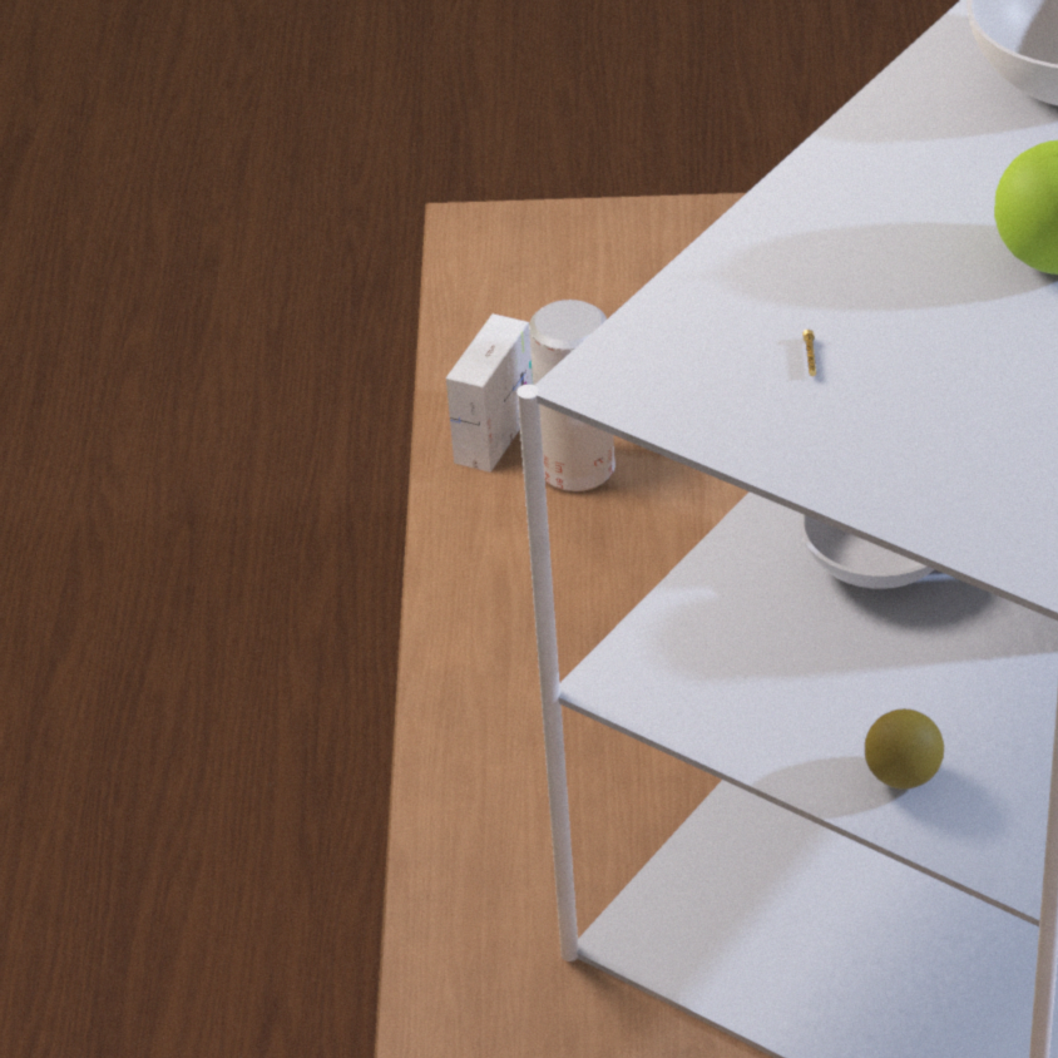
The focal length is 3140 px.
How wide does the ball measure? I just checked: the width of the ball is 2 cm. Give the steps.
True size = 2.0 cm (from the question)
There's nothing to calculate: the width is 2.0 cm.
